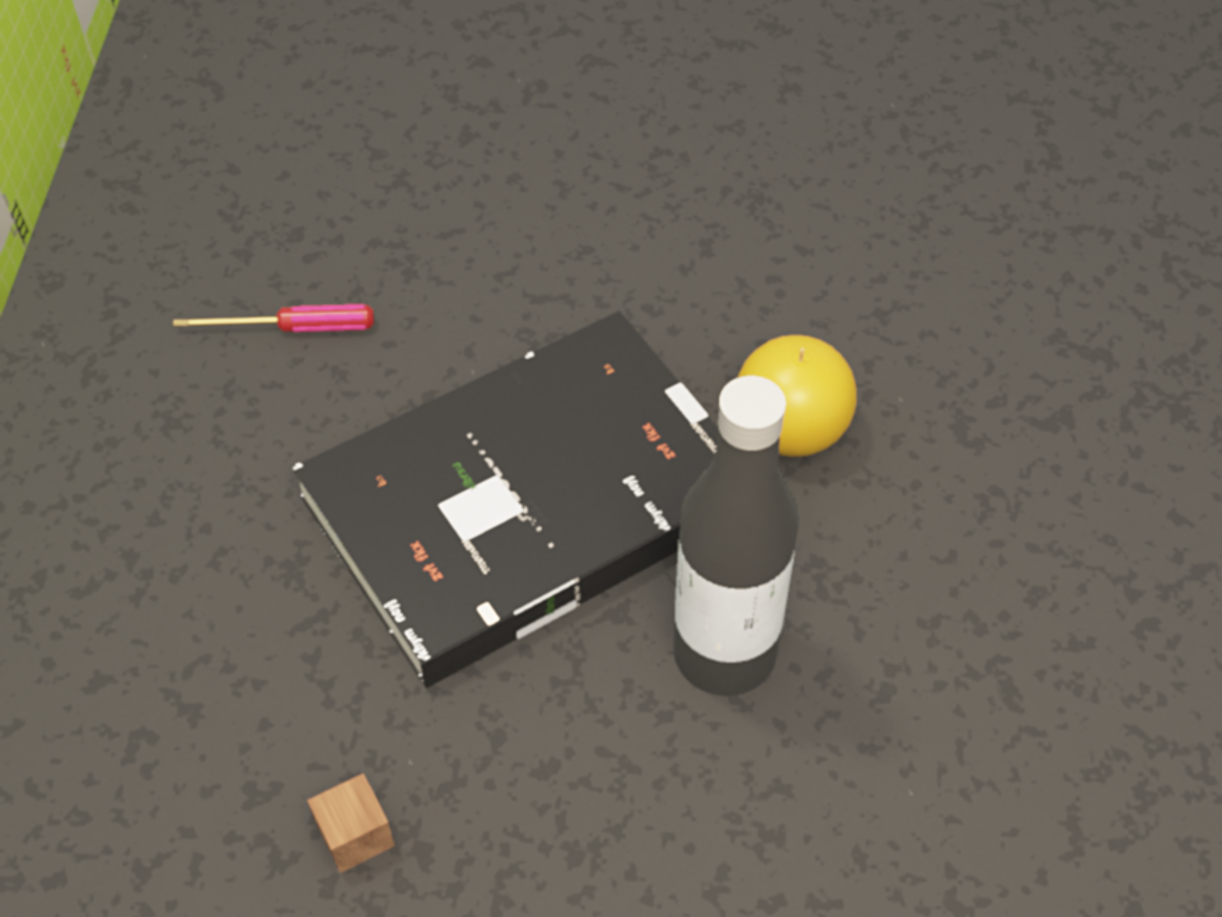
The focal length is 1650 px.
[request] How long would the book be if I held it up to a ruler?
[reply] 23 cm
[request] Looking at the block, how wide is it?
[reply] 3 cm
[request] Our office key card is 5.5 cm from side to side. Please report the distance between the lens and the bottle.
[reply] 81 cm
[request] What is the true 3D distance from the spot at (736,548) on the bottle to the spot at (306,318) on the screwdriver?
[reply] 39 cm
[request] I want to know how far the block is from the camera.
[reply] 85 cm
